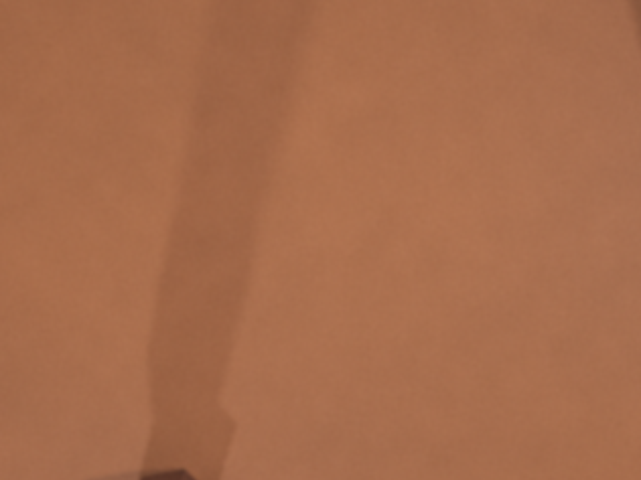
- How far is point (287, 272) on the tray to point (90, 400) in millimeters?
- 39mm
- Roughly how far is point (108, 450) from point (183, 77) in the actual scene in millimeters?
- 61mm
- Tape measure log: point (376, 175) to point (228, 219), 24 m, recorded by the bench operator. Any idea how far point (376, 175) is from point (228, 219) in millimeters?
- That 24 m doesn't fit this picture. I'd estimate 24mm.
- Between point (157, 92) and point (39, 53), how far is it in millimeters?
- 18mm
